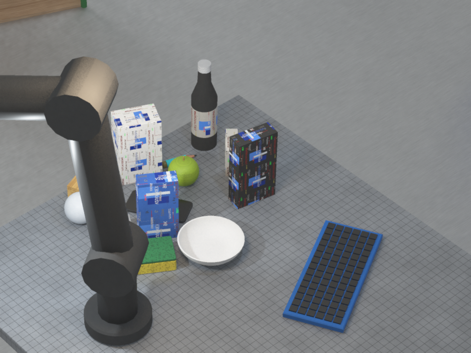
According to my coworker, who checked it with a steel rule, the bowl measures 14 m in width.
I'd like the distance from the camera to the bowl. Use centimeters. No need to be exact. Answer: 337 cm
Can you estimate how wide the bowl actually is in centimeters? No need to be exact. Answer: 14 m can't be right. It looks like about 14 cm.
